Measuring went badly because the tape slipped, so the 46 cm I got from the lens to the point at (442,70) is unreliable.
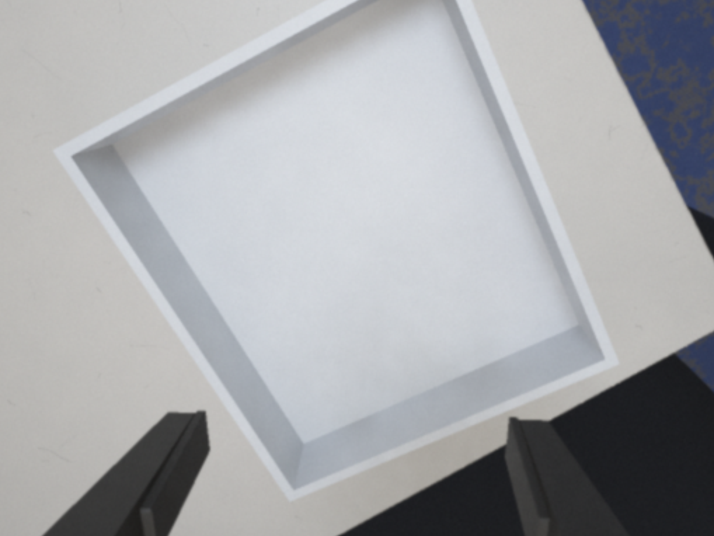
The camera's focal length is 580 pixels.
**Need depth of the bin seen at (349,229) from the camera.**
It's 43.3 cm away.

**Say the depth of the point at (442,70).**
It's about 39.4 cm away.

